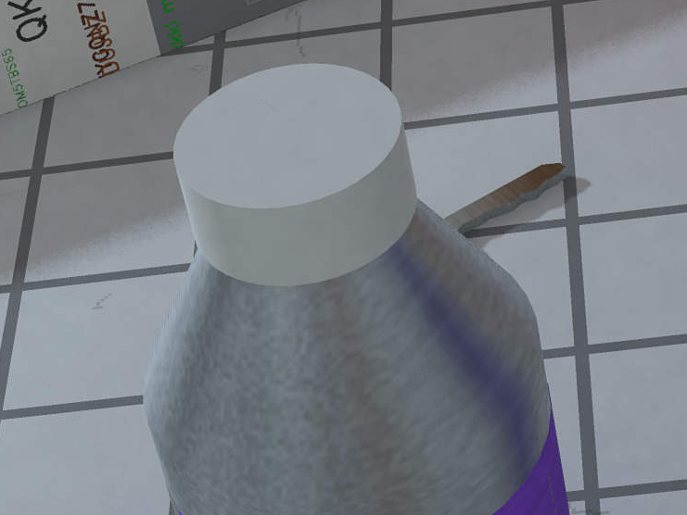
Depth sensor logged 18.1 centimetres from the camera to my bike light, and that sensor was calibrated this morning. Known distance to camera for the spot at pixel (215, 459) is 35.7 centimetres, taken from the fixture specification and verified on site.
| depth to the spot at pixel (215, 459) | 35.7 centimetres |
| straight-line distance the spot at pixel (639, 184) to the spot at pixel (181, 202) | 9.4 centimetres |
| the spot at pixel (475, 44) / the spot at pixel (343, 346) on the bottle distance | 24 centimetres |
